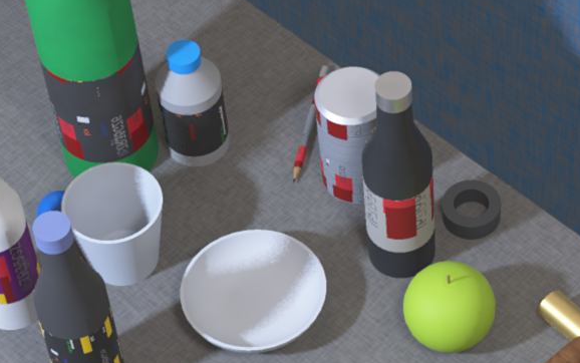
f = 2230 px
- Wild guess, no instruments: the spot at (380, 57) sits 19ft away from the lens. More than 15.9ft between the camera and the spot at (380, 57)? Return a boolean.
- False
